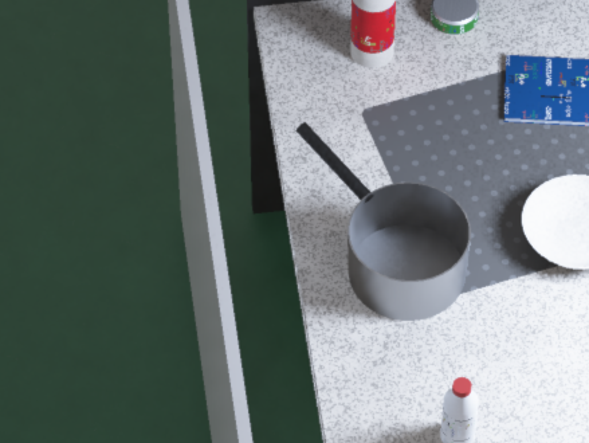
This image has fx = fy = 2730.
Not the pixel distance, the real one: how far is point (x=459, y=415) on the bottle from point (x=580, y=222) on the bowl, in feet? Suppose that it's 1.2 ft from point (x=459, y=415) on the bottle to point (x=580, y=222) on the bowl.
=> It's 1.2 ft, as stated.
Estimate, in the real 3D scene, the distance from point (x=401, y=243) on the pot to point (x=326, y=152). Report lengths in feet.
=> 0.5 ft
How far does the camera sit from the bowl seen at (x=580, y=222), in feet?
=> 10.9 ft from the camera.
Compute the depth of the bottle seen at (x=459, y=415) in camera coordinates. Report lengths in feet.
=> 10.1 ft.
